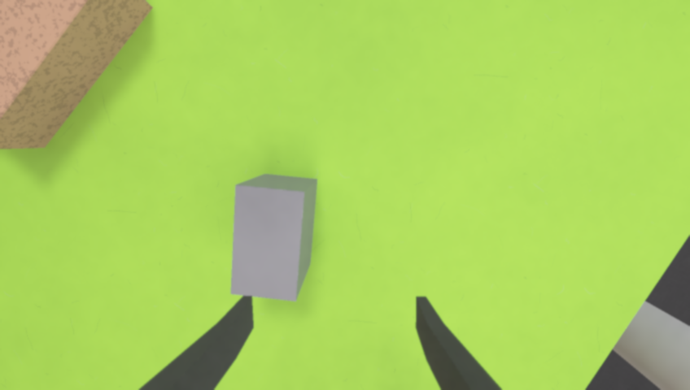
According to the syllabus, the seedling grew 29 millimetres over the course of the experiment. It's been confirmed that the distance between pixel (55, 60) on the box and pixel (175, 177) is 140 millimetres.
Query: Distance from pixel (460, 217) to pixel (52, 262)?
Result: 460 millimetres.
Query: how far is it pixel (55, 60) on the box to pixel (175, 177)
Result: 140 millimetres.
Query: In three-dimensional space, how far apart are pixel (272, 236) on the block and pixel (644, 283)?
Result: 395 millimetres.
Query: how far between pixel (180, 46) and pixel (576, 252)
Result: 465 millimetres.
